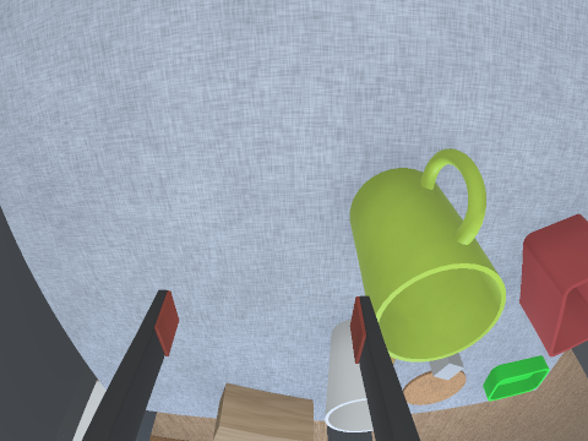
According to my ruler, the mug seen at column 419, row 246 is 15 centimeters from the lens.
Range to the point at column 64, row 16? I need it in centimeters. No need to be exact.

16

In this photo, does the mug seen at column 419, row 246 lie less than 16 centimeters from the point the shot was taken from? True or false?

true

